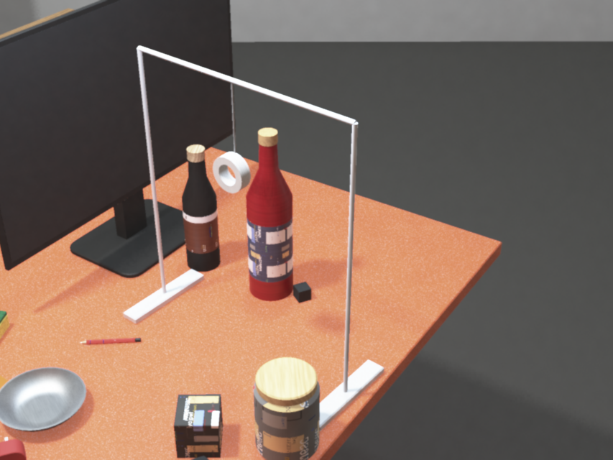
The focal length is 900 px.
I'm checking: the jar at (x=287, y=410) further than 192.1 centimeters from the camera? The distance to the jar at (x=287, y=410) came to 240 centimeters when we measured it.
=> Yes
